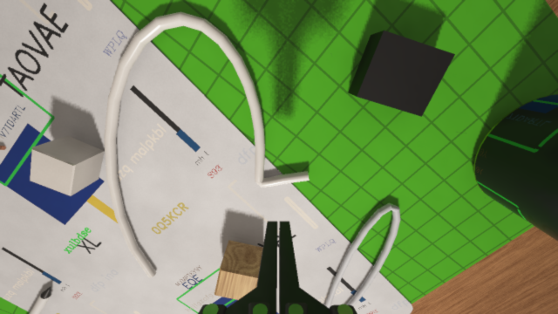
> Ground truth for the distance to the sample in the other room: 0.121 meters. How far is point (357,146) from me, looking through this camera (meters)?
0.149 meters
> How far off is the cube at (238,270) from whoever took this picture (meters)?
0.157 meters
